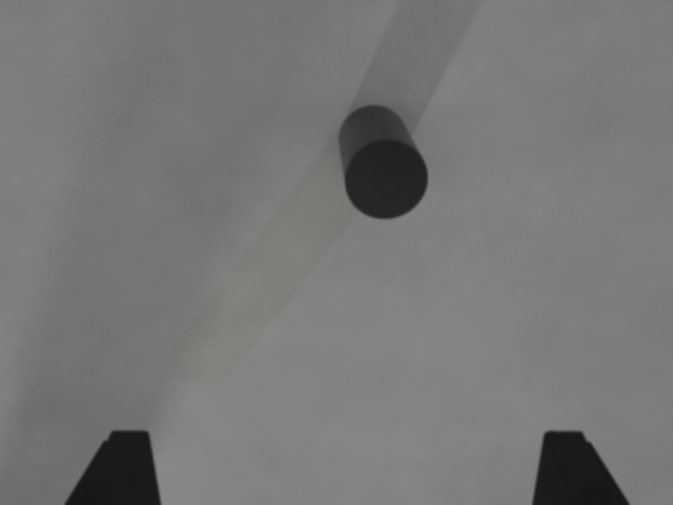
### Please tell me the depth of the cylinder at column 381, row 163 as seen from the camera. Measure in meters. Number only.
0.194

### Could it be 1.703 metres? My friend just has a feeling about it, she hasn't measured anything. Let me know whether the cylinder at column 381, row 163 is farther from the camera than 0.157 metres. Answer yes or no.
yes

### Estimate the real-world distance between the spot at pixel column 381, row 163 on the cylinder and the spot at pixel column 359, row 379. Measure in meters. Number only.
0.124

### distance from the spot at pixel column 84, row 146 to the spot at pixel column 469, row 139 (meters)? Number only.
0.143

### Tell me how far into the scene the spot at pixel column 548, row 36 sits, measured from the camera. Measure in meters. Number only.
0.228

